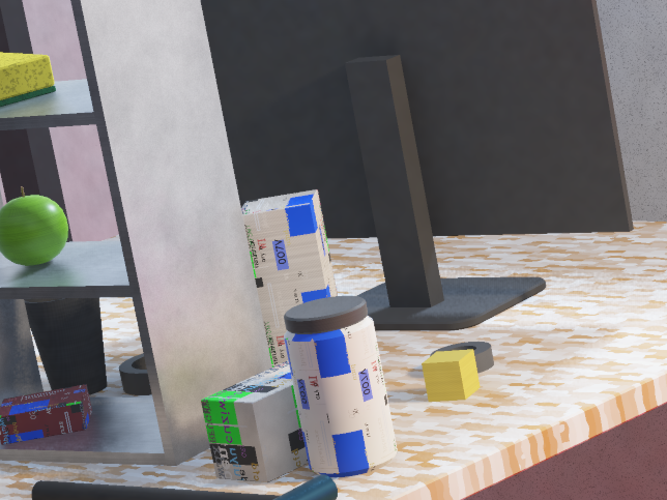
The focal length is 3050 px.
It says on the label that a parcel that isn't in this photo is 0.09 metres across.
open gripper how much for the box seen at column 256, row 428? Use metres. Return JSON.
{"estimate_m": 0.08}
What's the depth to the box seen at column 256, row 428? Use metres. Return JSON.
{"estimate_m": 2.75}
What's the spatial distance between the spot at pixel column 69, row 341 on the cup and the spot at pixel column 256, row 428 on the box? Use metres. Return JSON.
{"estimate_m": 0.48}
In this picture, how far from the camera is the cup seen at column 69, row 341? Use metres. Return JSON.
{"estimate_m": 3.19}
